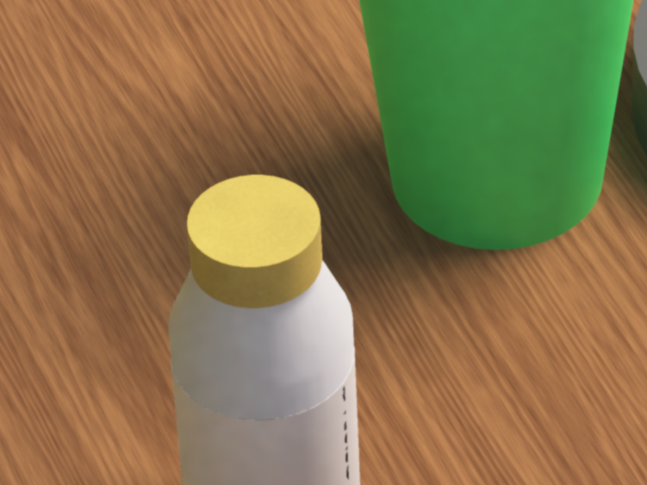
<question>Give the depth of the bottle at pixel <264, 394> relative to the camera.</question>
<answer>34.4 in.</answer>
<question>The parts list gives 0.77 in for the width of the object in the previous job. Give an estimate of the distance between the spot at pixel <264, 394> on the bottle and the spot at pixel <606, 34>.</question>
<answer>5.9 in.</answer>
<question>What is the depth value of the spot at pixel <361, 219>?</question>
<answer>40.1 in.</answer>
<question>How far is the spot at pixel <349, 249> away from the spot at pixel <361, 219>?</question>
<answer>0.5 in.</answer>
